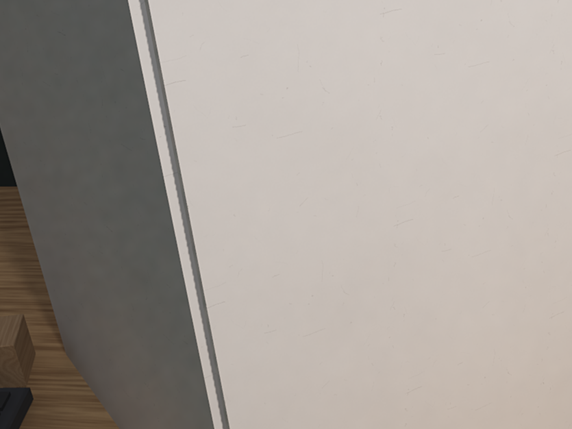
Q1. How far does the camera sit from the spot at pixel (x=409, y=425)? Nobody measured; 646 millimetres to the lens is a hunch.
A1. 482 millimetres

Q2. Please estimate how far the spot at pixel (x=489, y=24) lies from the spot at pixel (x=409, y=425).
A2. 203 millimetres

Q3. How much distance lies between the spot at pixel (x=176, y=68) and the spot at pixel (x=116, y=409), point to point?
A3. 319 millimetres

